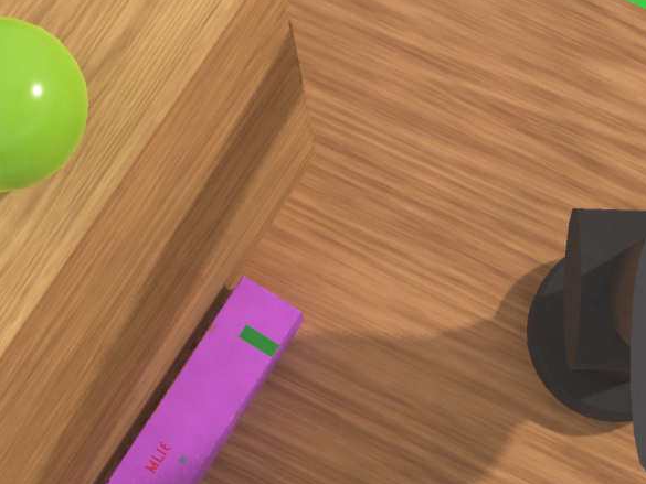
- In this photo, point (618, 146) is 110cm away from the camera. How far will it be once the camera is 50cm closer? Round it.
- 60cm.
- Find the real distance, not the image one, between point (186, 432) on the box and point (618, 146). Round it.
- 35cm.
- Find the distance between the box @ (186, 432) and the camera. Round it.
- 104cm.
